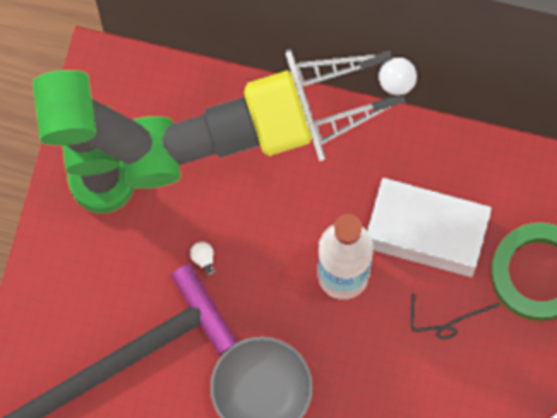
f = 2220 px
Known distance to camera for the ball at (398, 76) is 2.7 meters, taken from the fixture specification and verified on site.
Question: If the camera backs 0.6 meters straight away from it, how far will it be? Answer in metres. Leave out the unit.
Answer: 3.3

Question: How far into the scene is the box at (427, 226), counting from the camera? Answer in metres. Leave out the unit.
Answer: 2.9

